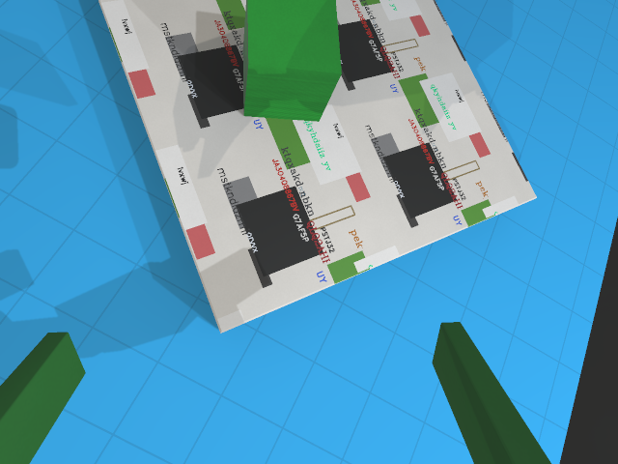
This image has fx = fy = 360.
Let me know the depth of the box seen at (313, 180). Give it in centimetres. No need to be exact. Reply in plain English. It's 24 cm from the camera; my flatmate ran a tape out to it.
The range from the camera to the box seen at (313, 180) is 24 cm.

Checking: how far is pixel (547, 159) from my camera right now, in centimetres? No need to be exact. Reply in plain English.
Relative to the camera, pixel (547, 159) sits at a depth of 33 cm.

